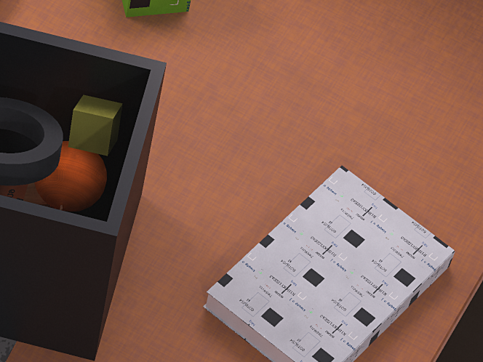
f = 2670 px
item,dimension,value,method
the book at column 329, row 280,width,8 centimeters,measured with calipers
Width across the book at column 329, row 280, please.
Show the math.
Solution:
Real size = 8.0 cm (given)
Answer: 8.0 cm
